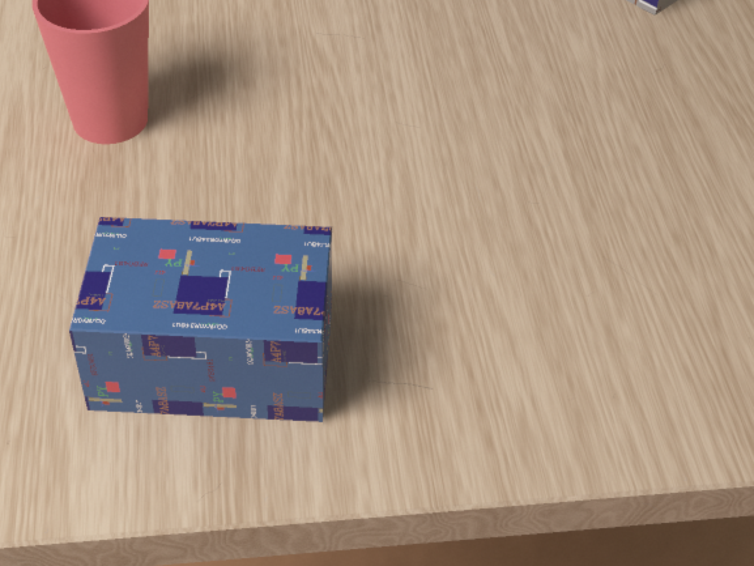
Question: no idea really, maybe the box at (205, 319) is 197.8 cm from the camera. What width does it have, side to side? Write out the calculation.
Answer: Distance ≈ 57.6 cm
Opposite edges: (74, 312), (330, 324)
Size in pixels = sqrt((330 - 74)^2 + (324 - 312)^2) = 256 px
Focal length ≈ 1240 px
True size = distance * size in pixels / focal length = 57.6 * 256 / 1240 = 11.9 cm
